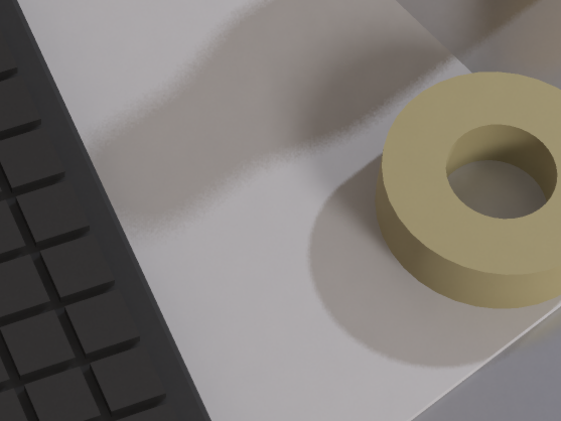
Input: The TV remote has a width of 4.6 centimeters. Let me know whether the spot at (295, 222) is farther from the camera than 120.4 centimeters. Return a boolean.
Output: false
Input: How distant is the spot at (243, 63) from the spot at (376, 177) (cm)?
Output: 5.5 centimeters
